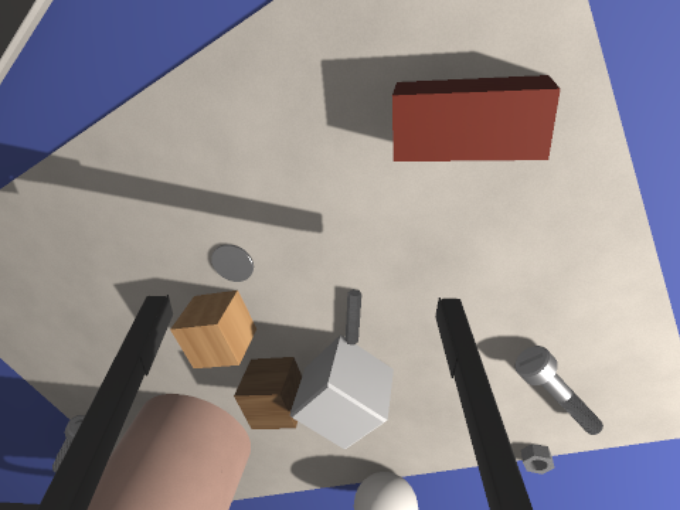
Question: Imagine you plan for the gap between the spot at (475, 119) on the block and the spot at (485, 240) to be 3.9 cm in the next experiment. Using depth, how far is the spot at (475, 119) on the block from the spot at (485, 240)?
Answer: 6.6 cm.

